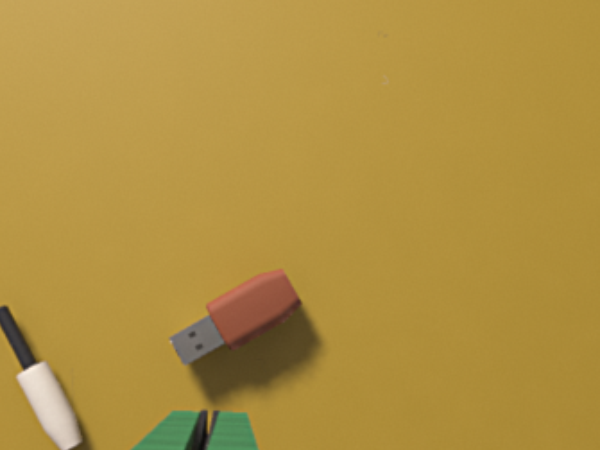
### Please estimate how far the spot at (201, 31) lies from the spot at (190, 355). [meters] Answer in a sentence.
As the crow flies, the spot at (201, 31) to the spot at (190, 355) is 0.086 m.

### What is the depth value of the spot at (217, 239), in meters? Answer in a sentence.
The camera sees the spot at (217, 239) at a depth of 0.196 m.

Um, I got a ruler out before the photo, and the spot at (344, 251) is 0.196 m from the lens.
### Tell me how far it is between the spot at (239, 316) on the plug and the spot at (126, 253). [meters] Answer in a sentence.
A straight line from the spot at (239, 316) on the plug to the spot at (126, 253) would be 0.036 m long.

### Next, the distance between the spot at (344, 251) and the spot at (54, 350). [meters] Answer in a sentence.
As the crow flies, the spot at (344, 251) to the spot at (54, 350) is 0.081 m.

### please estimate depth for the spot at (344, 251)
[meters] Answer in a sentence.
The camera sees the spot at (344, 251) at a depth of 0.196 m.

